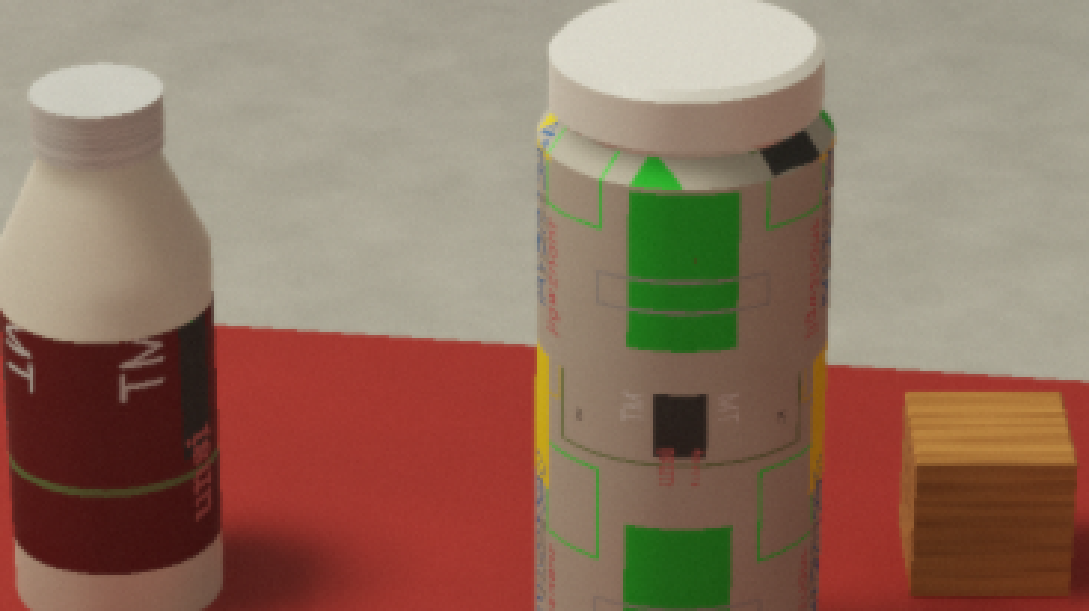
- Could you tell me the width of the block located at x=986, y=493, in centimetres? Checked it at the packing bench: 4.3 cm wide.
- 4.3 cm
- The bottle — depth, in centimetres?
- ~109.8 cm
